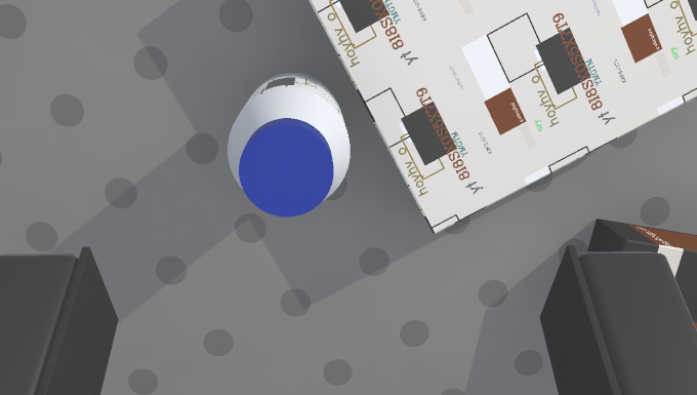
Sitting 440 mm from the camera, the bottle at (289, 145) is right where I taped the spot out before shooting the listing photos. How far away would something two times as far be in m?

0.88 m

